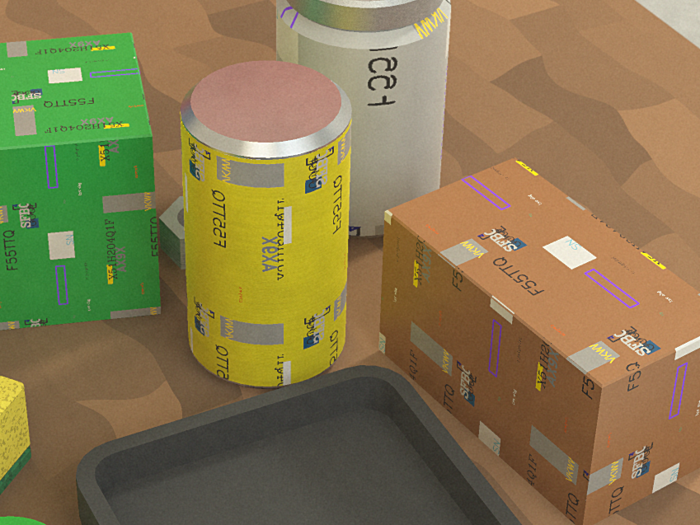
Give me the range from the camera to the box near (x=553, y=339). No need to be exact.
approx. 71cm
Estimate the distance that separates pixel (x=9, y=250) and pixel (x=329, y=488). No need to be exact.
approx. 17cm
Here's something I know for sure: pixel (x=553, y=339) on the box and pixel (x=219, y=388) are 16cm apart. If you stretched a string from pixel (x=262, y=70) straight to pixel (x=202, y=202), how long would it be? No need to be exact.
approx. 6cm
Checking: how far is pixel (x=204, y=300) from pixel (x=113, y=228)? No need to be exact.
approx. 6cm
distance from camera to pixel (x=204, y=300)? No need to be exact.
approx. 80cm
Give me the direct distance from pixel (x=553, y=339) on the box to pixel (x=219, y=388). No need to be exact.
16cm
